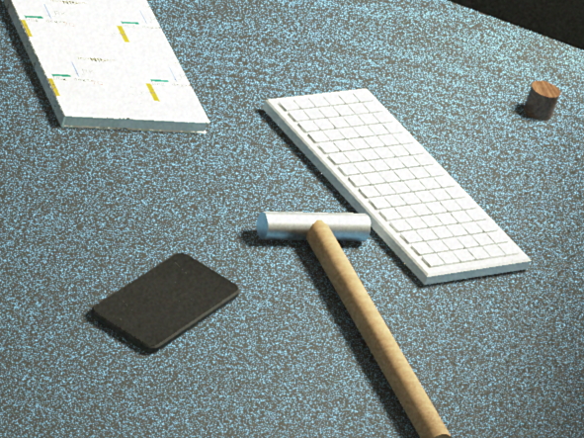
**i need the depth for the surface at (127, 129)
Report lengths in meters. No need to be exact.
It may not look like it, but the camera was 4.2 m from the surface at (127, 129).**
I'll go with the given 4.2 m.

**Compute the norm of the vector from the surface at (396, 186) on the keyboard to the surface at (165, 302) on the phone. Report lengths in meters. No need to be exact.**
I get 0.5 m.

